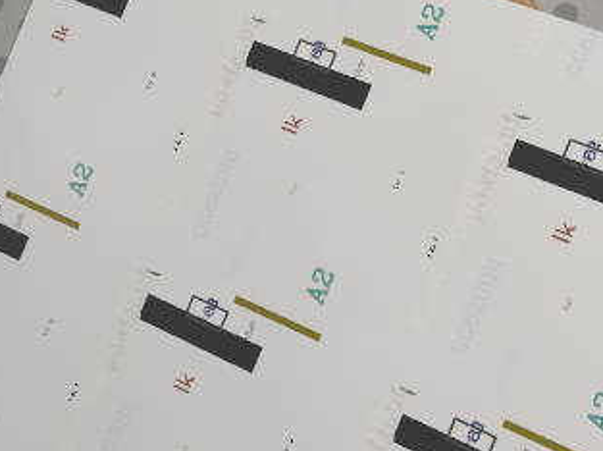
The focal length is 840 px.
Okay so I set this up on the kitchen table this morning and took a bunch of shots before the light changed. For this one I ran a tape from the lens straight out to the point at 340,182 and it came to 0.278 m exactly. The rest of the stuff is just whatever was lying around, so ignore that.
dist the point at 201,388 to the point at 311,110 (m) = 0.1
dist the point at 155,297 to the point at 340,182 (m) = 0.075
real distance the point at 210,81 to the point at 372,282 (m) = 0.089
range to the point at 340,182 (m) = 0.278
